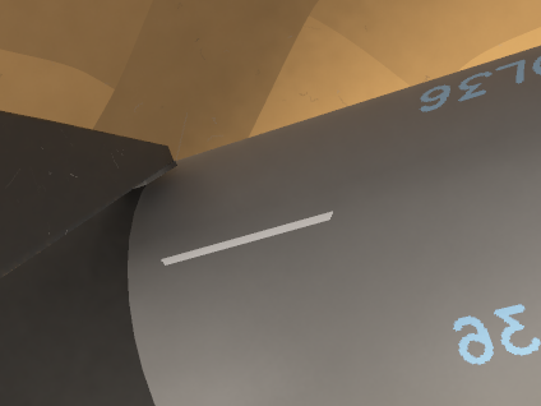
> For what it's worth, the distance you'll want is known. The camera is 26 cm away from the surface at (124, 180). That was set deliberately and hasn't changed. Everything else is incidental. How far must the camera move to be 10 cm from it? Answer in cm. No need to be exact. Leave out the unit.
16
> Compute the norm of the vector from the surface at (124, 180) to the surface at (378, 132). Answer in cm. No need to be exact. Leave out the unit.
6
